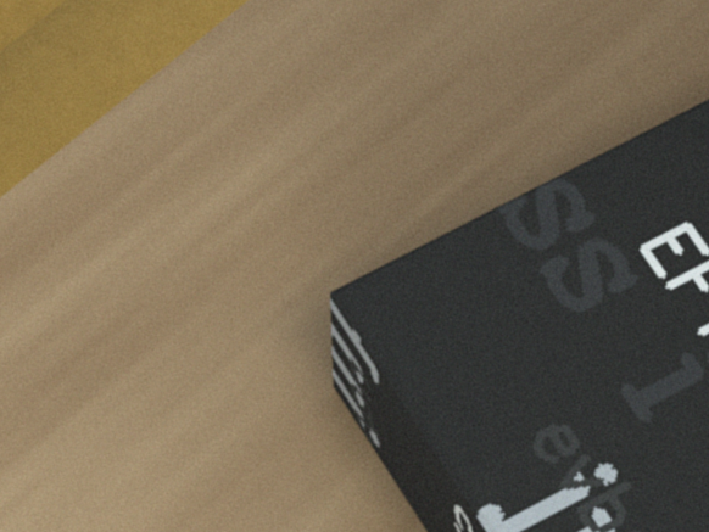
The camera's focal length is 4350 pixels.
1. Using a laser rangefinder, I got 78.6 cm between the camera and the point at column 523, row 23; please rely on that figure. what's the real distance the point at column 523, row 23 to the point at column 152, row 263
Measured point to point, the point at column 523, row 23 and the point at column 152, row 263 are 8.2 cm apart.
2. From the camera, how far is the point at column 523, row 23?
The depth of the point at column 523, row 23 is 78.6 cm.
